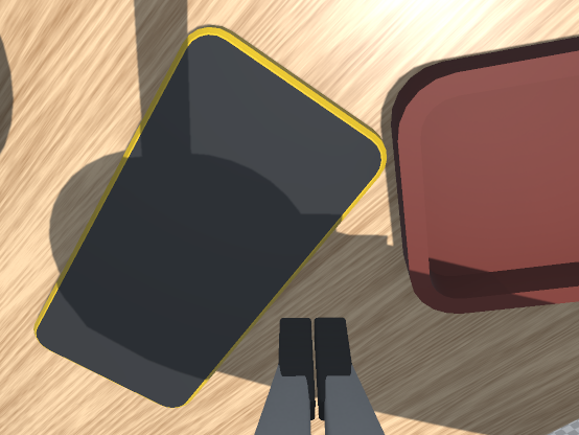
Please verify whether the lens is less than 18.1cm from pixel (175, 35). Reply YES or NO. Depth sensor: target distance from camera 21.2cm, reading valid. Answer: NO.
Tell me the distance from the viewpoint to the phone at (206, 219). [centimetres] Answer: 24.1cm.
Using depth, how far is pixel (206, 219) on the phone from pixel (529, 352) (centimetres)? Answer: 19.8cm.
